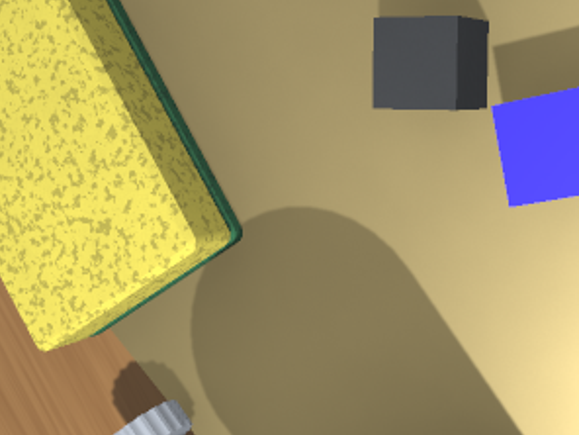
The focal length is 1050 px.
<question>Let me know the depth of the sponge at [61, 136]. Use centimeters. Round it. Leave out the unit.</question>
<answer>31</answer>
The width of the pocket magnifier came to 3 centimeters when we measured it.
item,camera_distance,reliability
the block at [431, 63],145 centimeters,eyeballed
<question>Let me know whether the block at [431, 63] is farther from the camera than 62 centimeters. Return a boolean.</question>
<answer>false</answer>
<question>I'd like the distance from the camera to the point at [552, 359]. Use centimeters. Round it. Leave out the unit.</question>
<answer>27</answer>
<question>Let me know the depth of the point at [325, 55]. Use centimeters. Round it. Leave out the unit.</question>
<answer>30</answer>
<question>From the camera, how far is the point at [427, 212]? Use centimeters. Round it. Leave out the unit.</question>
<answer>29</answer>
